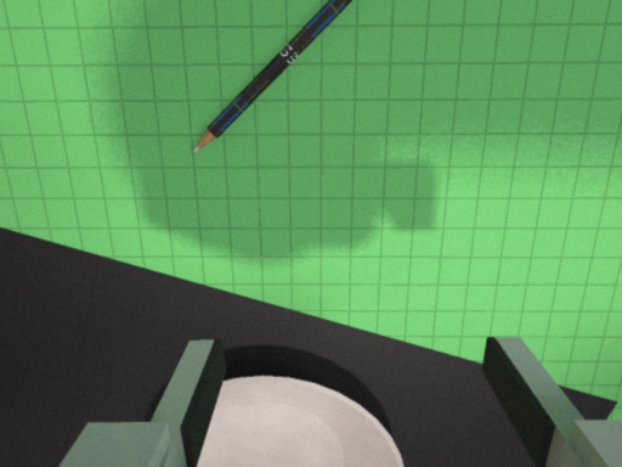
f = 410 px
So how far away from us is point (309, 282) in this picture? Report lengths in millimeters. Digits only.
224

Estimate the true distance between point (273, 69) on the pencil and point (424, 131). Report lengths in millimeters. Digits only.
78

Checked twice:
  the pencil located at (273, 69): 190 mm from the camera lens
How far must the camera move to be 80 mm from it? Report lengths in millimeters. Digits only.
110

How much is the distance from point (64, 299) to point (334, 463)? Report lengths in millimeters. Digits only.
192

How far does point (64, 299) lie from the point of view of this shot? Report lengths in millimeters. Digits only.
234

